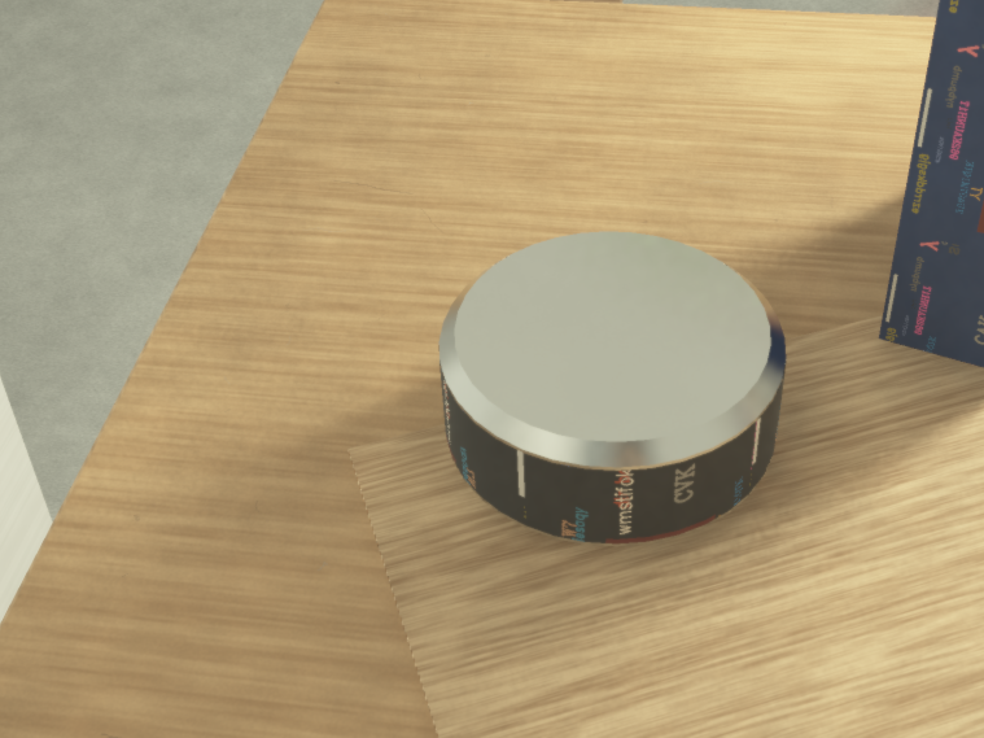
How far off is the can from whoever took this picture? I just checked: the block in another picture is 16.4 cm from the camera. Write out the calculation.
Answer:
Actual size: about 8.0 cm
Edge pixels: (442, 388), (782, 388)
Apparent size = 782 - 442 = 340 px
Focal length: about 1400 px
Distance = focal length * actual size / apparent size = 1400 * 8.0 / 340 = 32.9 cm
